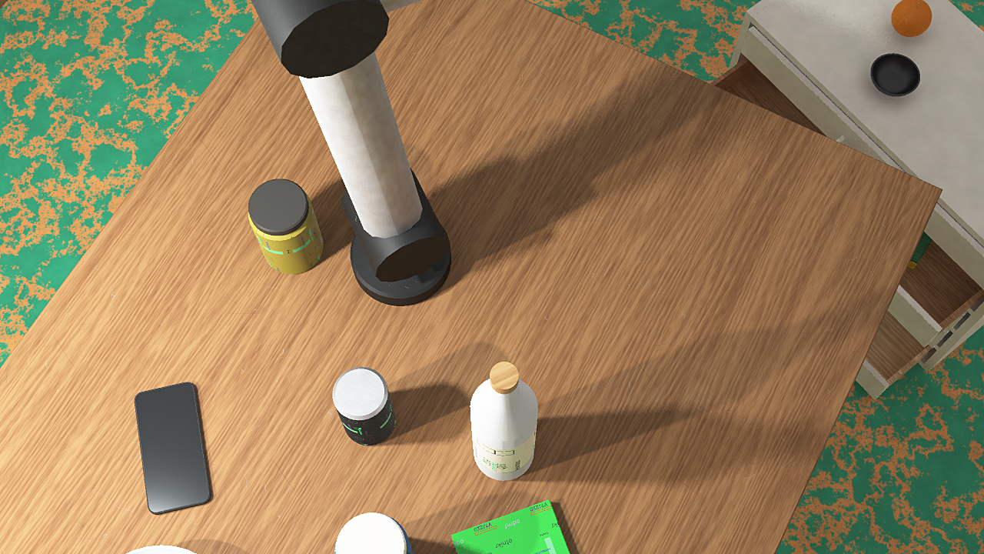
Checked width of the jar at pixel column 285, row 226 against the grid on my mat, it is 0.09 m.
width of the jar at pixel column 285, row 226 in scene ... 0.09 m
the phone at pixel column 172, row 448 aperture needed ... 0.09 m
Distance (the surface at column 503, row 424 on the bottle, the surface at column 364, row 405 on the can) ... 0.22 m
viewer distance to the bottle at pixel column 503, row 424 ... 1.58 m
